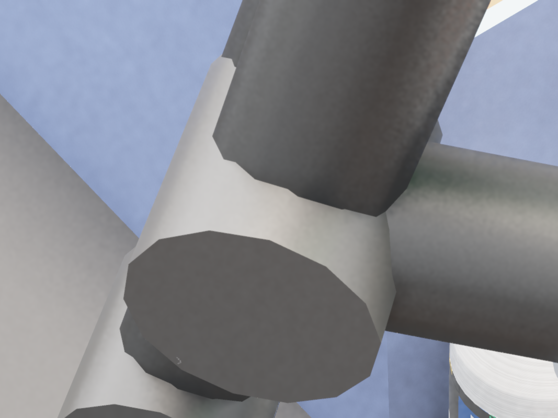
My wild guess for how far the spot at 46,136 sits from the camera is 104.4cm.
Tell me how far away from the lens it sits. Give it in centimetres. 89.1cm
